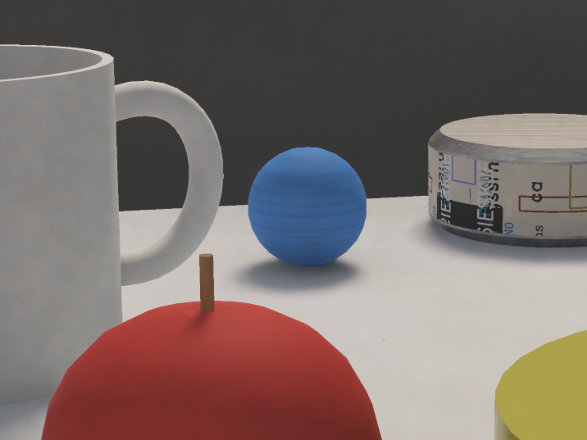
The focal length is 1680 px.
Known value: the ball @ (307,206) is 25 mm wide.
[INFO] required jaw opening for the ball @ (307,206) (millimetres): 25
